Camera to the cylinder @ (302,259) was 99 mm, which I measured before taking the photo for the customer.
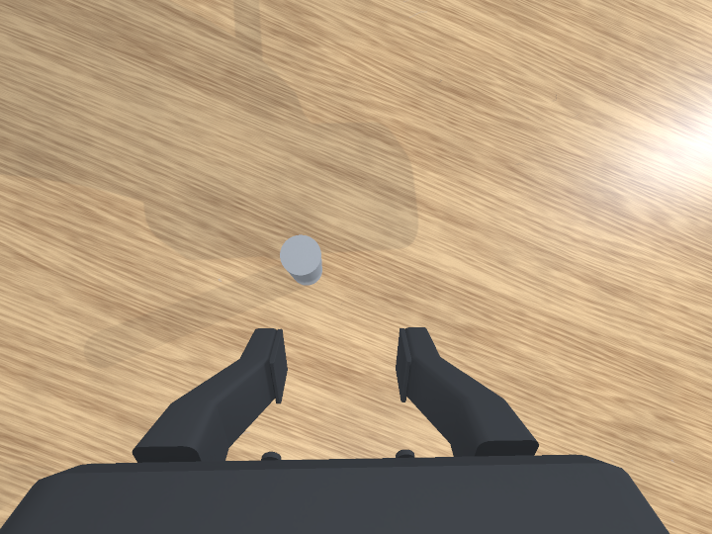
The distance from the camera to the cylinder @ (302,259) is 99 mm.
